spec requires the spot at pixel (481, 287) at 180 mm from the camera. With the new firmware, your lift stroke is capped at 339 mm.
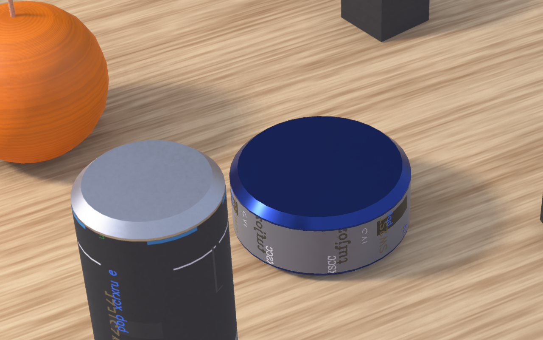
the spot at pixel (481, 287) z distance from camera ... 593 mm
